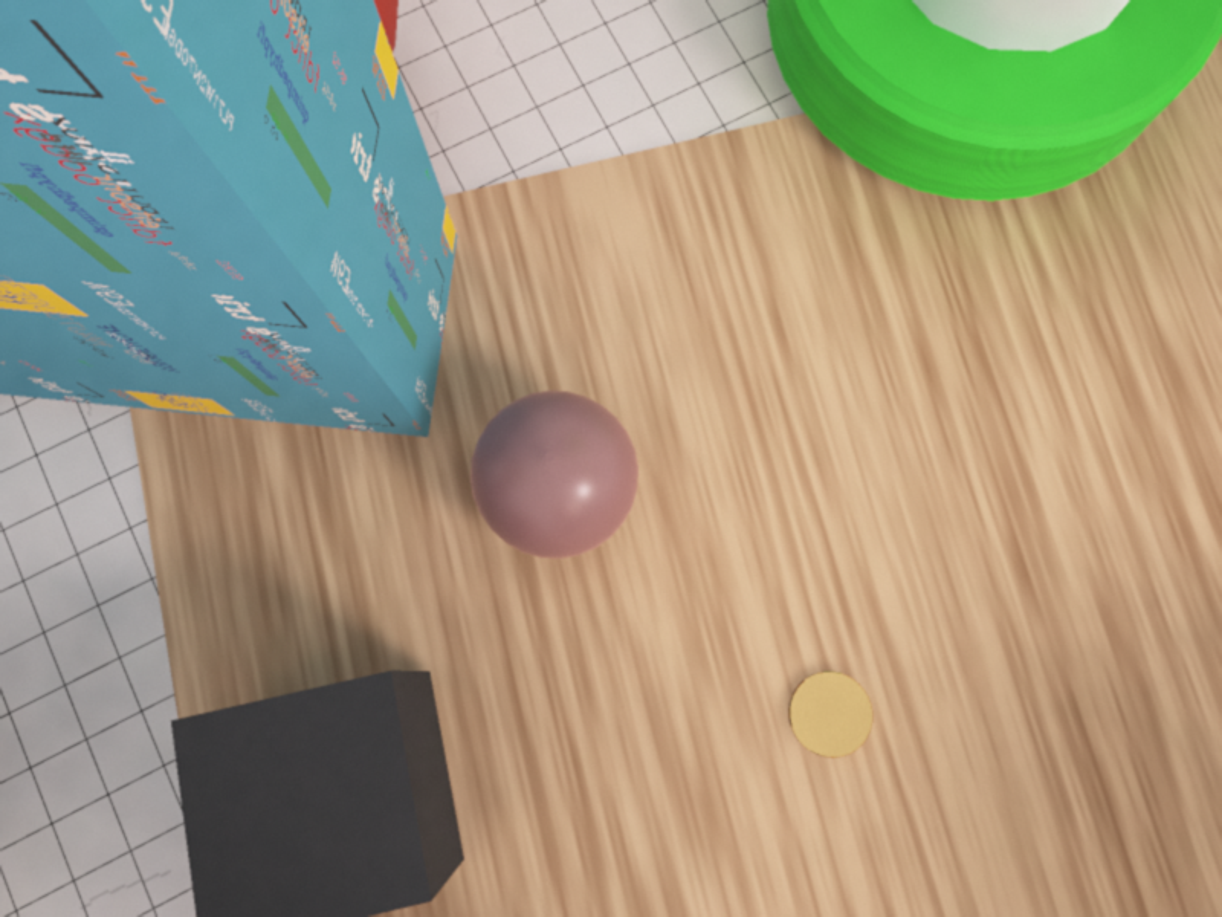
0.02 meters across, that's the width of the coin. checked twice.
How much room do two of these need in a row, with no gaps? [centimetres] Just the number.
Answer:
4
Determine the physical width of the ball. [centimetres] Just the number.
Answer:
3.7
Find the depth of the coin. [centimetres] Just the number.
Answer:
24.2
